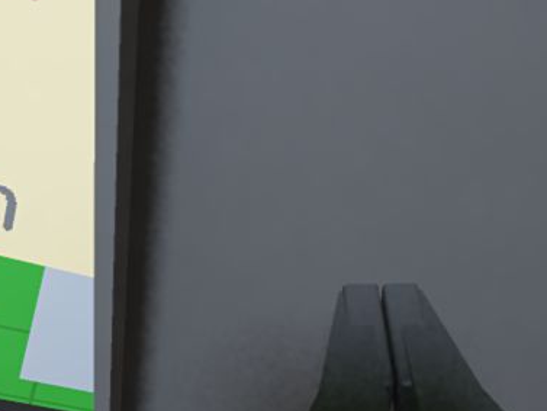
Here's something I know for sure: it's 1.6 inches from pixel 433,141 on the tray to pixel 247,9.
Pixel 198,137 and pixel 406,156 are 1.5 inches apart.
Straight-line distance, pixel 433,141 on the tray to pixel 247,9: 1.6 inches.
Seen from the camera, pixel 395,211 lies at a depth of 4.9 inches.
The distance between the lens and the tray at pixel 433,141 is 4.5 inches.
